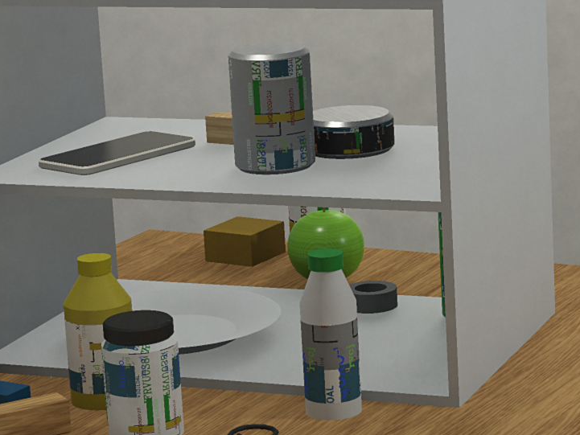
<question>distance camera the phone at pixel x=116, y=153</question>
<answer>2.26 metres</answer>
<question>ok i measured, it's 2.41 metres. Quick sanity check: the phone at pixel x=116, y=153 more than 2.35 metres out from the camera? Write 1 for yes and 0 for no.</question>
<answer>1</answer>
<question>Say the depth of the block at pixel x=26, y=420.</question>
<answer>2.18 metres</answer>
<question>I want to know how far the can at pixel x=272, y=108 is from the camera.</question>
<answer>2.3 metres</answer>
